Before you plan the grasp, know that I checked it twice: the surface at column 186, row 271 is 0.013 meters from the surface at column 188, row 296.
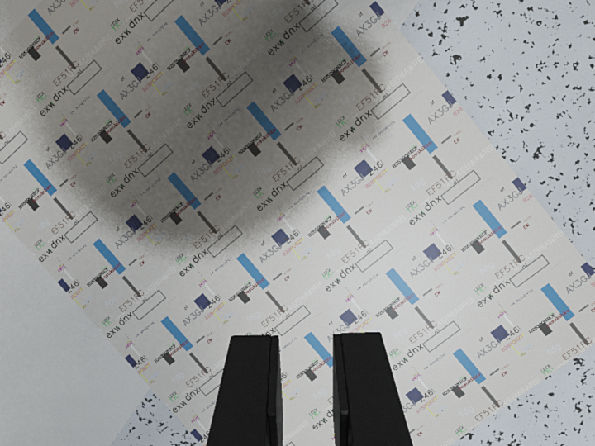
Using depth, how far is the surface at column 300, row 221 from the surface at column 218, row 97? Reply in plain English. Measured in 3D, the distance from the surface at column 300, row 221 to the surface at column 218, row 97 is 0.07 meters.
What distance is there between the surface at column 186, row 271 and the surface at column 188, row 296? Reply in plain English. Measured point to point, the surface at column 186, row 271 and the surface at column 188, row 296 are 0.013 meters apart.
